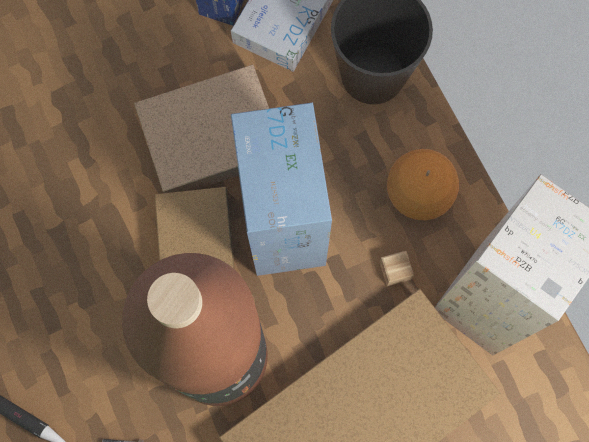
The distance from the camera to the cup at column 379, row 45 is 0.9 metres.
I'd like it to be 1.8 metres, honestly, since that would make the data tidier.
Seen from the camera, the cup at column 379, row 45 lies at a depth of 0.9 metres.
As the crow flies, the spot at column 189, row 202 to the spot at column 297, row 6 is 0.22 metres.
